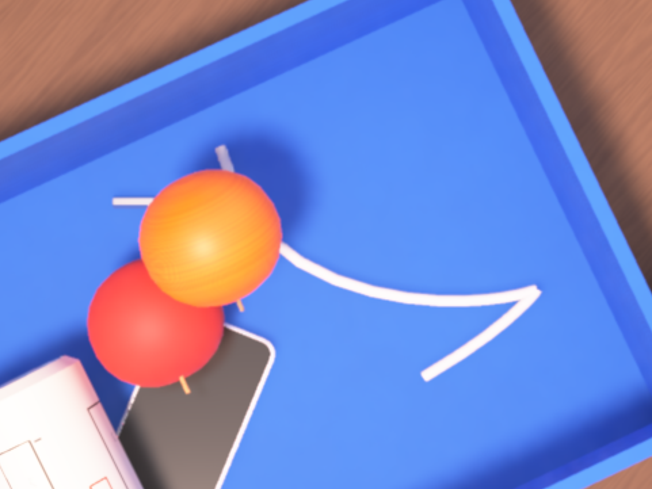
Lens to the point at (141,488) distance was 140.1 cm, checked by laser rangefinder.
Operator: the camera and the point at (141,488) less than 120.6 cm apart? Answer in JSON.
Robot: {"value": false}
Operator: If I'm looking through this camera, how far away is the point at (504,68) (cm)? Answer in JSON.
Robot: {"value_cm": 143.2}
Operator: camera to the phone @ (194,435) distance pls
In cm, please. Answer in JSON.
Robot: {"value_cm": 145.8}
